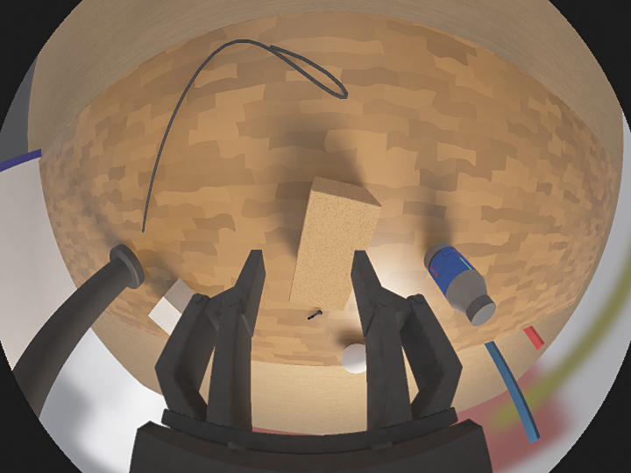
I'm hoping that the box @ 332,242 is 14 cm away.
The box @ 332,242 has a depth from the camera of 16 cm.
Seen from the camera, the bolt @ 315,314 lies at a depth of 28 cm.
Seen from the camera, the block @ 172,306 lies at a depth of 24 cm.
